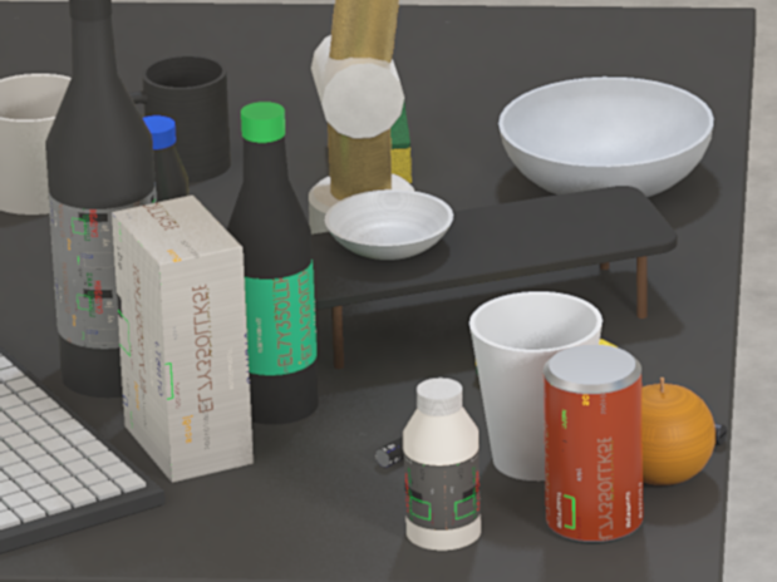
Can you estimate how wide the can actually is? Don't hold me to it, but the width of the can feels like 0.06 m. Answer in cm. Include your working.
Distance: about 324.1 cm
Edges: (545, 444), (642, 444)
Span in pixels = 642 - 545 = 97 px
Focal length: about 4830 px
Real span = distance * span in pixels / focal length = 324.1 * 97 / 4830 = 6.5 cm
